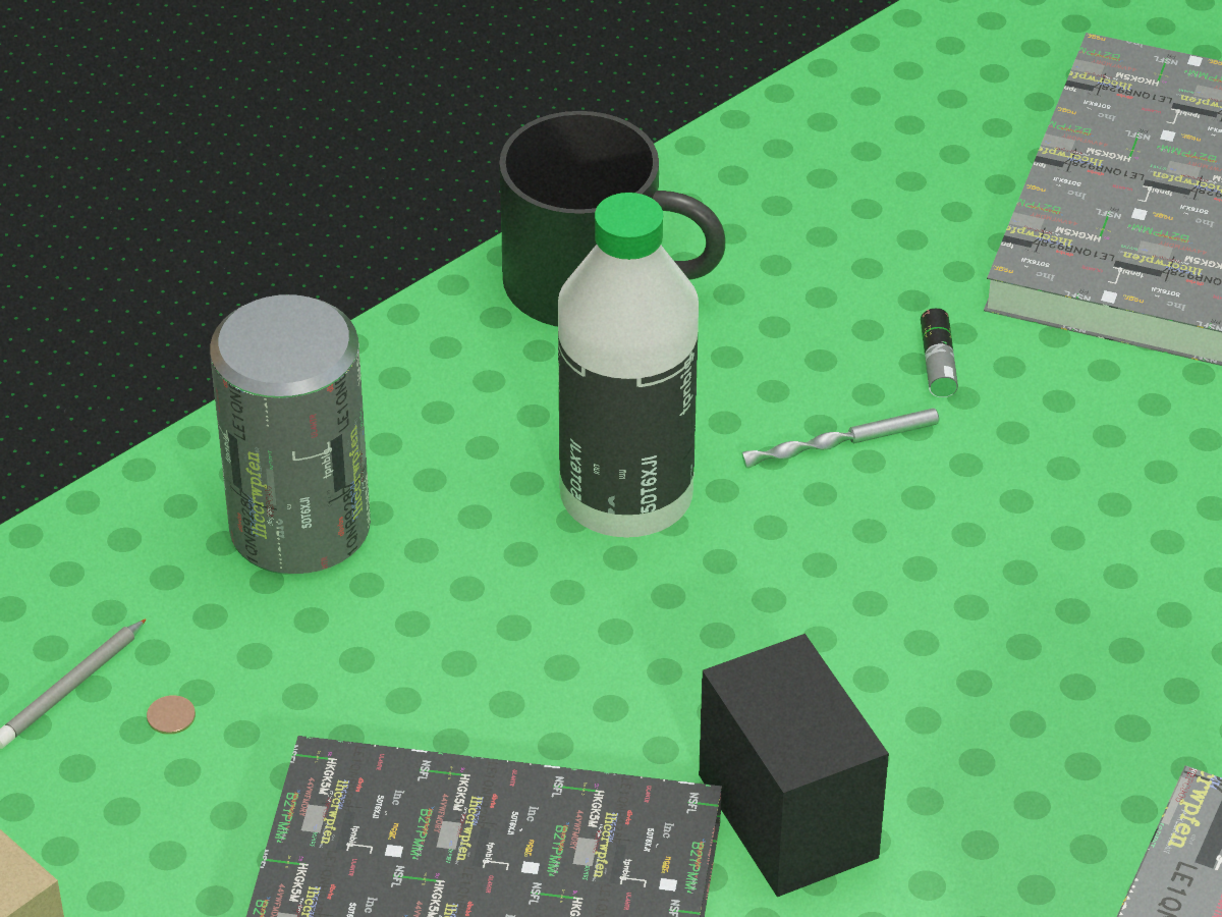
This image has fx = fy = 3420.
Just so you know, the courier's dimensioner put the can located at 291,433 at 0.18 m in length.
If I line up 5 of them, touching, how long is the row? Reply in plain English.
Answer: That would be 0.9 m.
